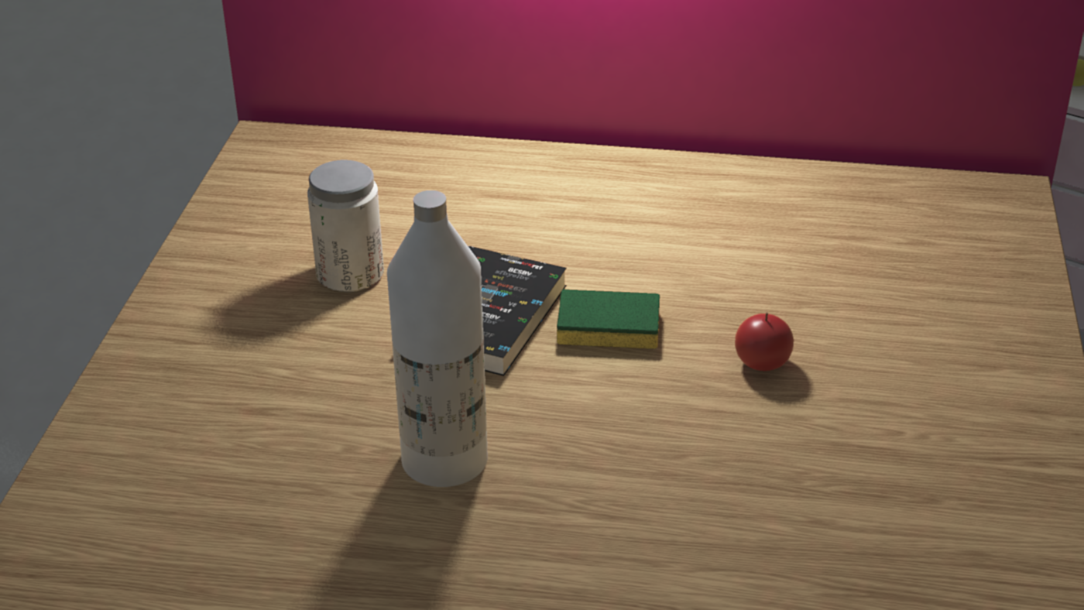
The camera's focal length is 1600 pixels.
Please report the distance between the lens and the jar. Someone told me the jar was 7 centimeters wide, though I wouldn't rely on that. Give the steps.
Actual size ~ 7.7 cm
Opposite edges: (311, 228), (379, 223)
Size in the image = sqrt((379 - 311)**2 + (228 - 223)**2) = 68 px
Depth = focal length * actual size / size in the image = 1600 * 7.7 / 68 = 181.2 cm
